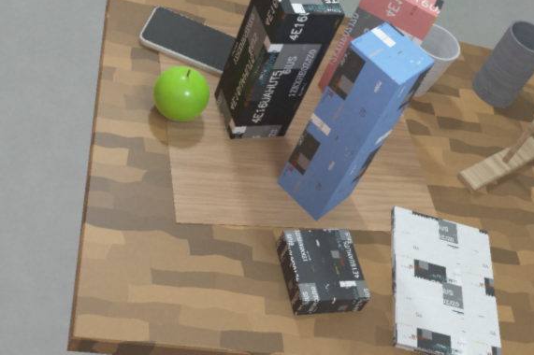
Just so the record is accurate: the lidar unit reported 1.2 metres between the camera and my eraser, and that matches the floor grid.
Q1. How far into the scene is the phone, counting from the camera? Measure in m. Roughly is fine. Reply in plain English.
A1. I'd say 1.07 metres.

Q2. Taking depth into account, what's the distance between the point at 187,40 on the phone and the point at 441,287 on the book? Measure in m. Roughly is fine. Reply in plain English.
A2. Roughly 0.43 metres.

